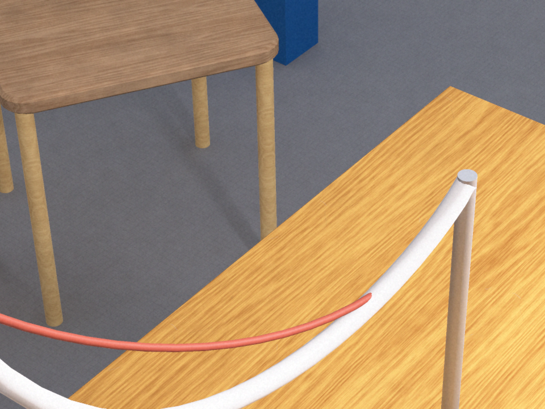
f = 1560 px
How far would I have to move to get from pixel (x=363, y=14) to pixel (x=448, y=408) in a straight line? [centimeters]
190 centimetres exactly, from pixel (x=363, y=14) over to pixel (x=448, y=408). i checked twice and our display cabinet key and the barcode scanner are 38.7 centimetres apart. 190 centimetres
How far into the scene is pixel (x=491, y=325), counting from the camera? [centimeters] approx. 107.9 centimetres
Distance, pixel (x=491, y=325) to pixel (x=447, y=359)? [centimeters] approx. 19.8 centimetres
